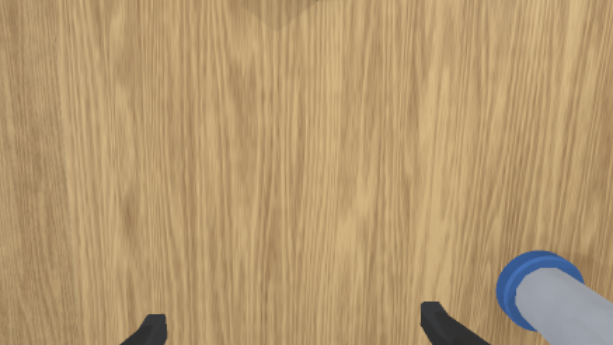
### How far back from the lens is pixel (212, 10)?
It's 403 millimeters away.

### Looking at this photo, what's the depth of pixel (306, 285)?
Somewhere near 460 millimeters.

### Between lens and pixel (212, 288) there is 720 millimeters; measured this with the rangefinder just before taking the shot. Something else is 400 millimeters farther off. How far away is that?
Going by the figure you gave, it's 1120 millimeters.

